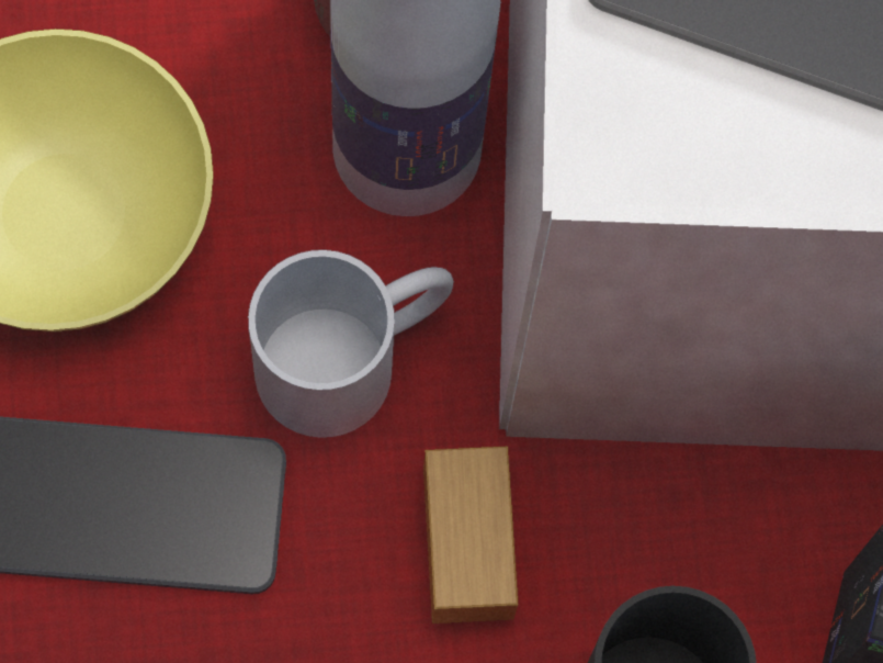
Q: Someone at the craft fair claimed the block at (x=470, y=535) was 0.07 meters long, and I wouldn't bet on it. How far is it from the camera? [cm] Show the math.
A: Physical span ≈ 8.3 cm
Endpoints: (465, 448), (475, 621)
Apparent span = sqrt((475 - 465)^2 + (621 - 448)^2) = 173 px
Focal length ≈ 2820 px
Depth = focal length * physical span / apparent span = 2820 * 8.3 / 173 = 135.3 cm
